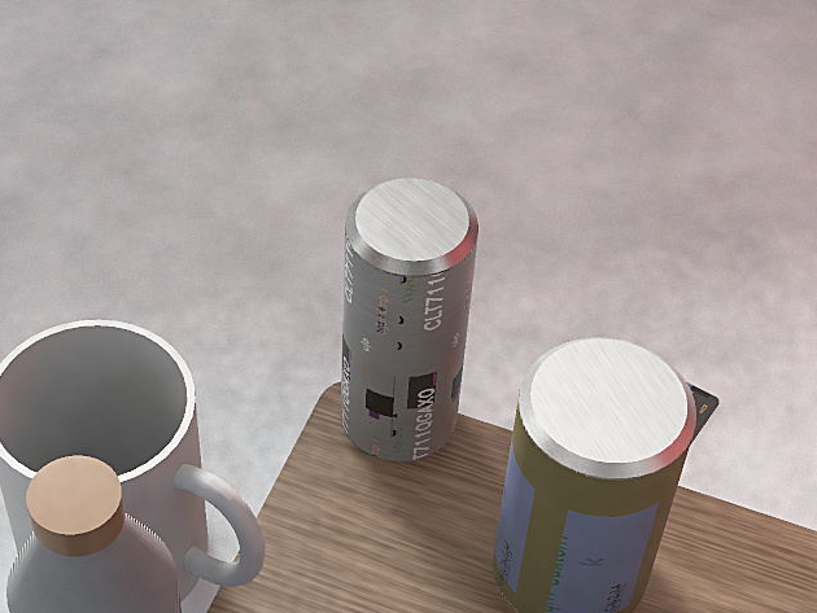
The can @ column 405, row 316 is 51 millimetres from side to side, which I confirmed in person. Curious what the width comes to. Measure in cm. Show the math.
True size ≈ 5.1 cm, as given
So the width is 5.1 cm.
